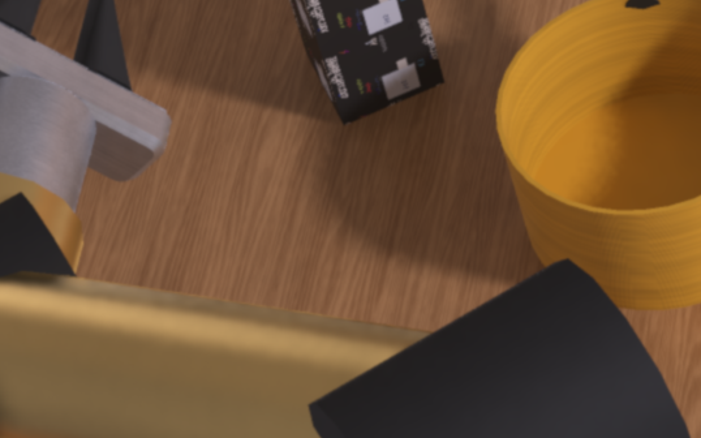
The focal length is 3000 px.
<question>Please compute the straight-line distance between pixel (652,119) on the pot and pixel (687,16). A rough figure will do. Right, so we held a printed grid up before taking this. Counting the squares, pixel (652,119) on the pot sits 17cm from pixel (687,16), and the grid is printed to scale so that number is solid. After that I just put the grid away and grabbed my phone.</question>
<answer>17cm</answer>
